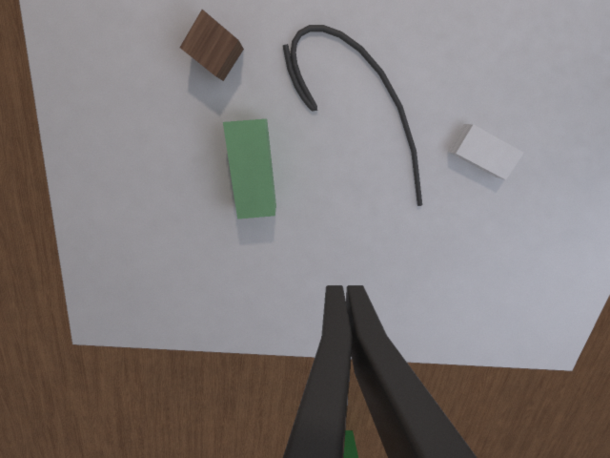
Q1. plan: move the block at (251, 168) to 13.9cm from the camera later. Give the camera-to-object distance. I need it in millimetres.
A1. The camera is 317 mm from the block at (251, 168).

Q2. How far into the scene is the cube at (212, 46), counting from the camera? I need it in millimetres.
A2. It's 283 mm away.

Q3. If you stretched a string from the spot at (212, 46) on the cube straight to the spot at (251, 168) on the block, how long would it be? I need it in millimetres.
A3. Straight line: 114 mm.

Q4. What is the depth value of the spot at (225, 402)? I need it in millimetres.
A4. 1481 mm, roughly.

